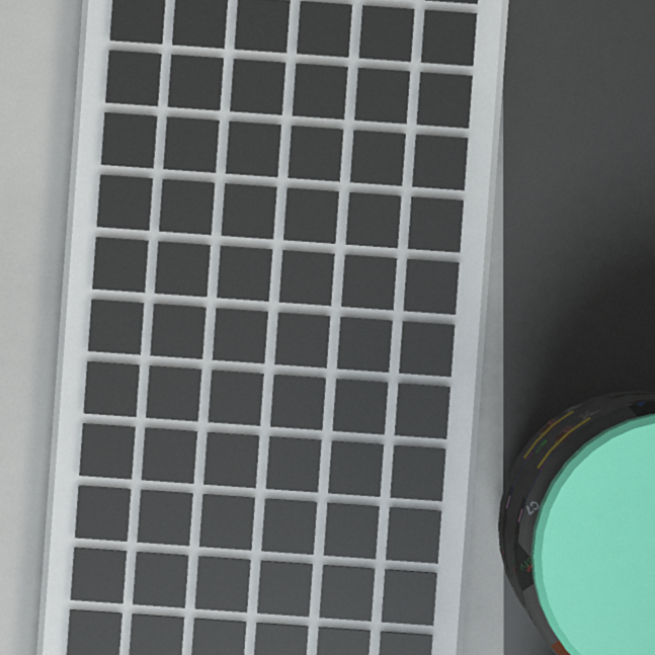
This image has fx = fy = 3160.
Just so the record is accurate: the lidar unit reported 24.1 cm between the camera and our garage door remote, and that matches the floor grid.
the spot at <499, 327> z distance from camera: 97.8 cm
